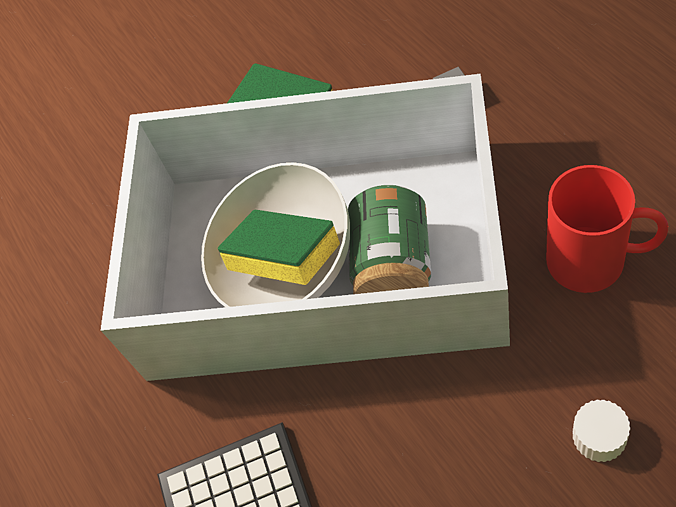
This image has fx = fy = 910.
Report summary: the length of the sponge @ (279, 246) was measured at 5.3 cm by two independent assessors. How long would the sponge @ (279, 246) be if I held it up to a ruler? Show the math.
Physical span ~ 5.3 cm (as stated)
So the length is 5.3 cm.
